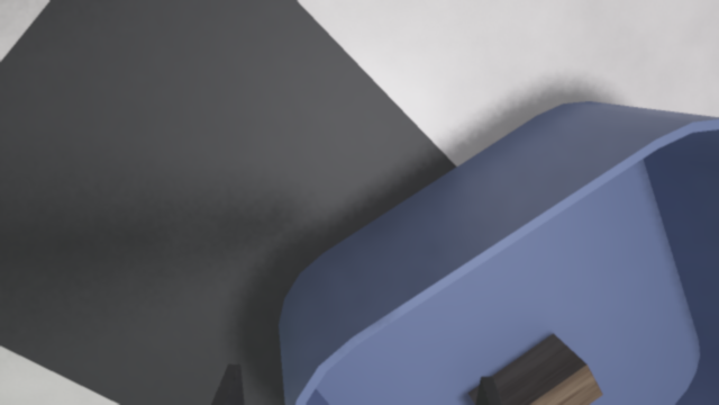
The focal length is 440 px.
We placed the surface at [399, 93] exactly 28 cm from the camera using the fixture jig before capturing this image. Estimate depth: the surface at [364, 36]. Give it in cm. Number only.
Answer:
26.5
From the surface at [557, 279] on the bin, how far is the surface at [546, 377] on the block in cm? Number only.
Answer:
7.6
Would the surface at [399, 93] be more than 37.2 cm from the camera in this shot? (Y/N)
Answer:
N
